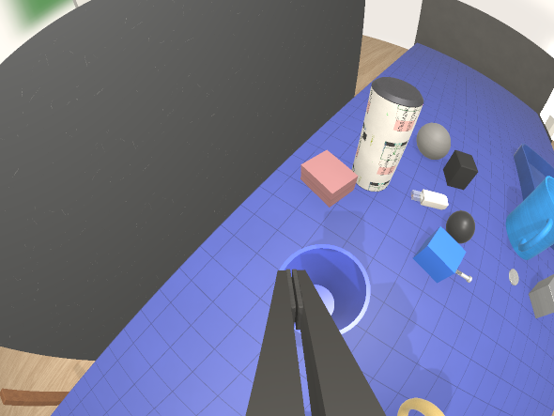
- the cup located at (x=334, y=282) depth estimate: 191 mm
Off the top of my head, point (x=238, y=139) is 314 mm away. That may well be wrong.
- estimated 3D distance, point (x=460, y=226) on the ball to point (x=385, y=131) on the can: 140 mm
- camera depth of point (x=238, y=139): 606 mm
